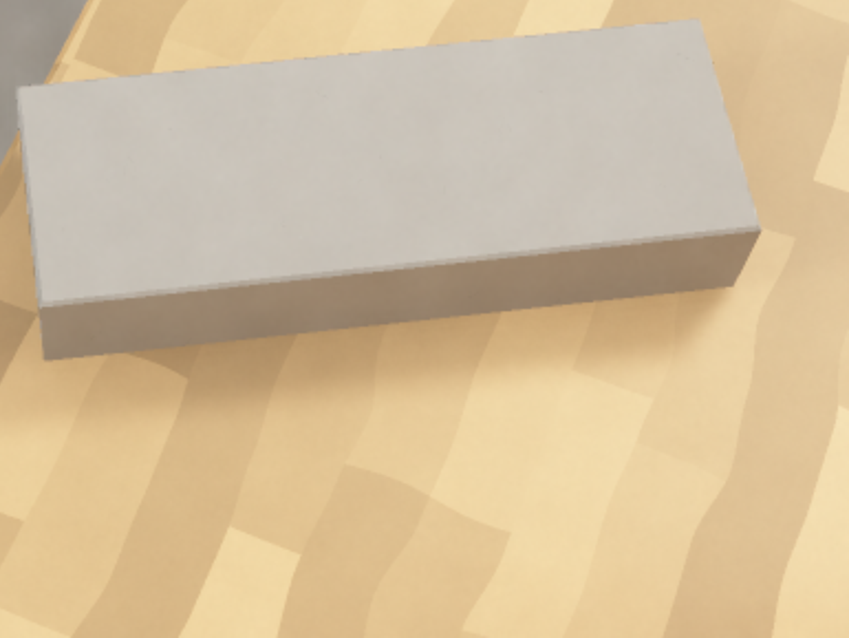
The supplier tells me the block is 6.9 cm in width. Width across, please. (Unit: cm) 6.9
